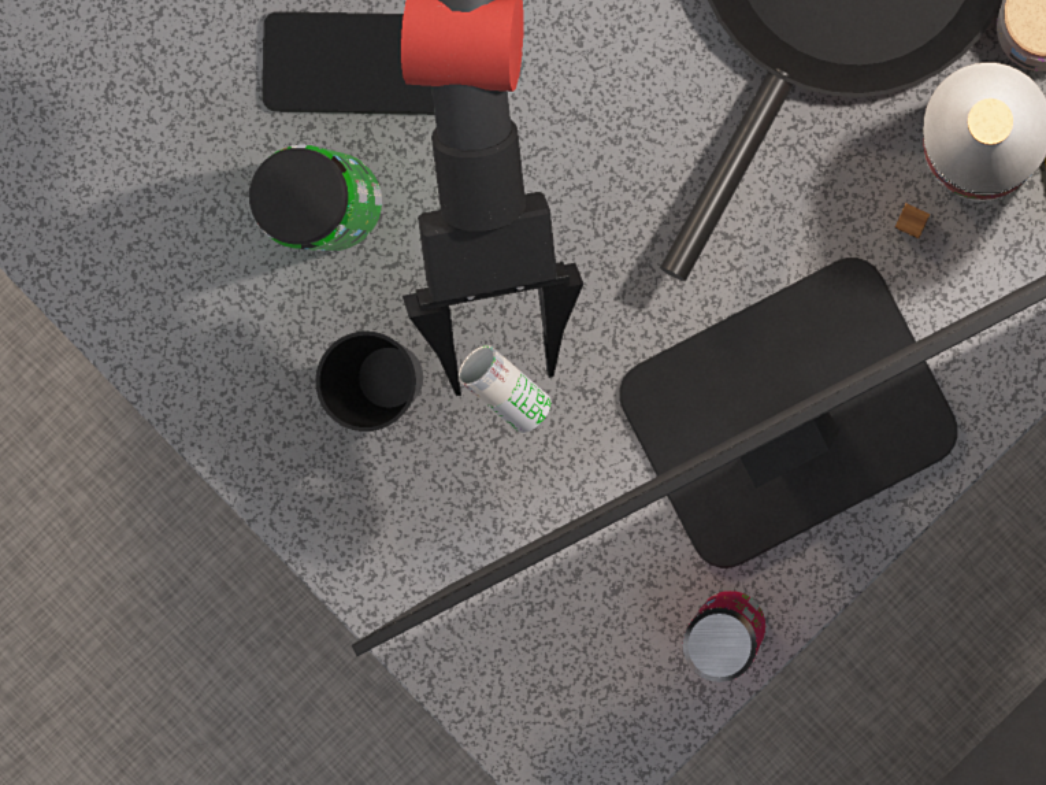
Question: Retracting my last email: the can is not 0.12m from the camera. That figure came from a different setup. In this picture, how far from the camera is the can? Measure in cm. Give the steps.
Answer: Physical span ≈ 5.2 cm
Opposite edges: (691, 619), (756, 652)
Span in the image = √((756 - 691)² + (652 - 619)²) = 73 px
Focal length ≈ 3130 px
Depth = focal length × physical span / span in the image = 3130 × 5.2 / 73 = 223.0 cm
